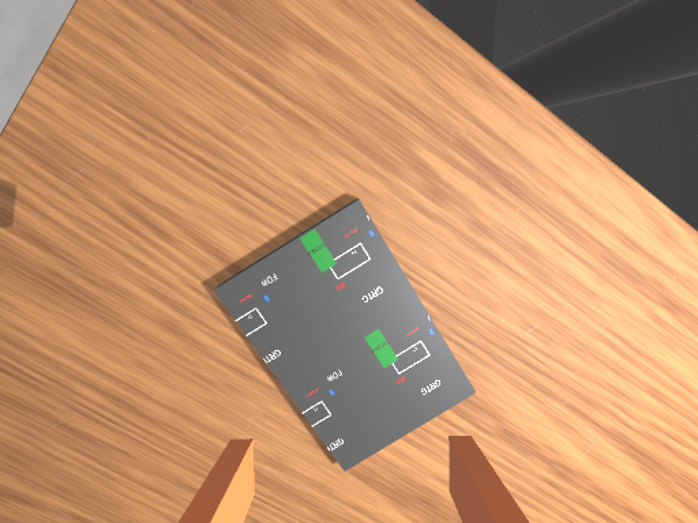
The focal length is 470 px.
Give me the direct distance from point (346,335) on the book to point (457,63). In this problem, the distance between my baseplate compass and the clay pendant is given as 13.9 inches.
Roughly 9 inches.
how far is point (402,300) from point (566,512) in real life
My estimate is 10.9 inches.
